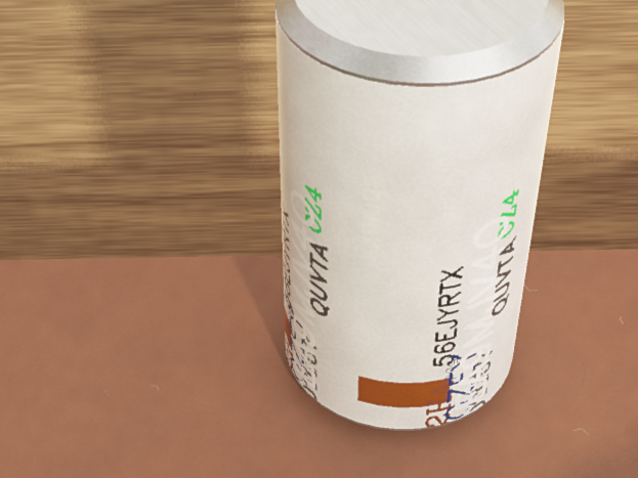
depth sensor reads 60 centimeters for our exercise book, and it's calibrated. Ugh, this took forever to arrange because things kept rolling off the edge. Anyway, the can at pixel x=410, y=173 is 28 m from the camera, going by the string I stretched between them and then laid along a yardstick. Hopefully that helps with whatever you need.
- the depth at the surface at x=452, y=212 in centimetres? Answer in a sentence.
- It's about 28.3 centimeters away.
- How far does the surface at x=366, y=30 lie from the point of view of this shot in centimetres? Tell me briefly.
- 26.7 centimeters, roughly.
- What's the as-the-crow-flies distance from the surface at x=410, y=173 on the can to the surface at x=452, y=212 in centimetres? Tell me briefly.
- Roughly 1.6 centimeters.
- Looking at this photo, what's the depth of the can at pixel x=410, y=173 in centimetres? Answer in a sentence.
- Roughly 27.5 centimeters. The 28 m figure must have the wrong number or unit.
